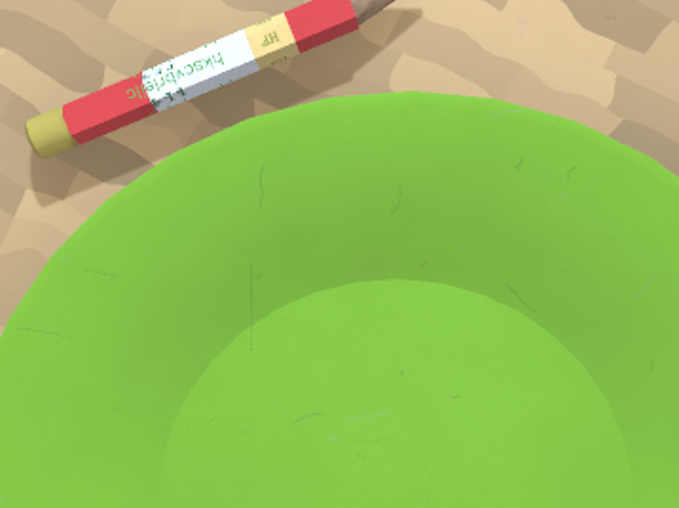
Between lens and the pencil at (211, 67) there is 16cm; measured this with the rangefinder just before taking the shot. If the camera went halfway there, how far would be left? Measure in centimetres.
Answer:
8
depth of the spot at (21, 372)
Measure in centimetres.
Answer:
16
